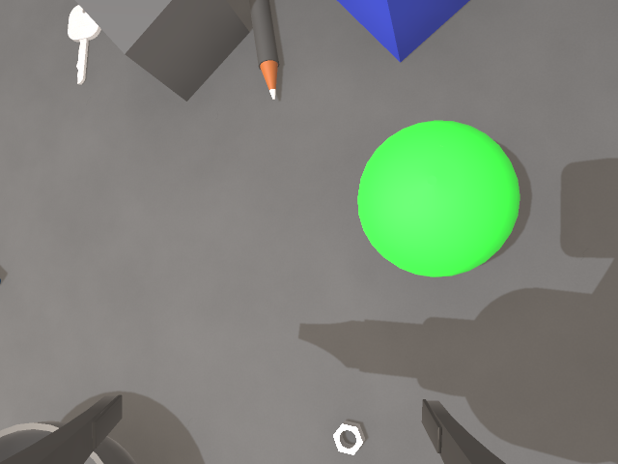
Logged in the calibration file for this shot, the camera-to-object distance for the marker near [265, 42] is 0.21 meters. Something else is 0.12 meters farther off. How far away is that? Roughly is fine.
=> 0.33 meters
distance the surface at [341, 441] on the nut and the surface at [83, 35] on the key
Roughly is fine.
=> 0.25 meters
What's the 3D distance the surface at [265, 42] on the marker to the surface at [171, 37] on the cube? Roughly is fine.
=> 0.04 meters
